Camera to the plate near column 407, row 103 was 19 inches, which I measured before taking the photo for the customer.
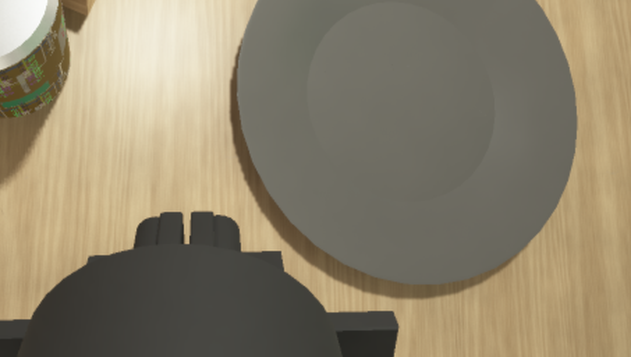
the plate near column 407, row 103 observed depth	19 inches
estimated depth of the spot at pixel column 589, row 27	22.1 inches
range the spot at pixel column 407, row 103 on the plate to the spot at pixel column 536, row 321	8 inches
